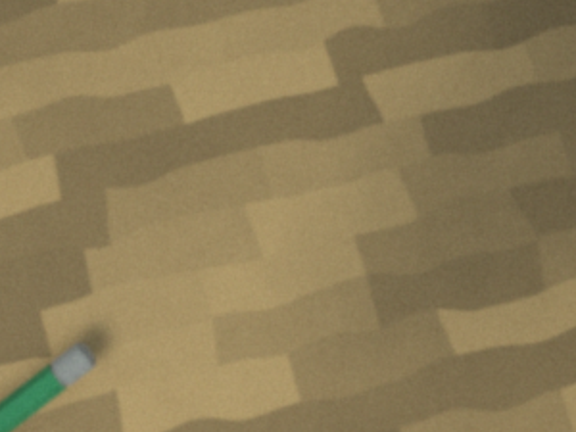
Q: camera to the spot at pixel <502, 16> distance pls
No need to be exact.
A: 0.22 metres
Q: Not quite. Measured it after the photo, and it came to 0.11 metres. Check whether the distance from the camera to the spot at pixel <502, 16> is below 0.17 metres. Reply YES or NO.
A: YES
